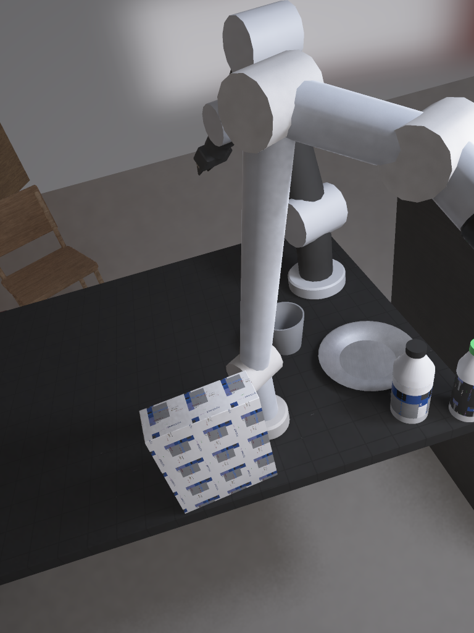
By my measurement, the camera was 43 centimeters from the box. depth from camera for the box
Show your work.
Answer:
Distance = 43.0 cm (as stated)
Answer: 43.0 cm
